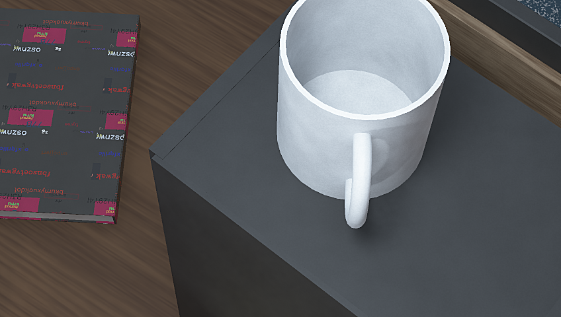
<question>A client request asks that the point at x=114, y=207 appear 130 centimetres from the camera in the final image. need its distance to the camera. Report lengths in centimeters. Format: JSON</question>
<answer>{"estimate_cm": 97.9}</answer>
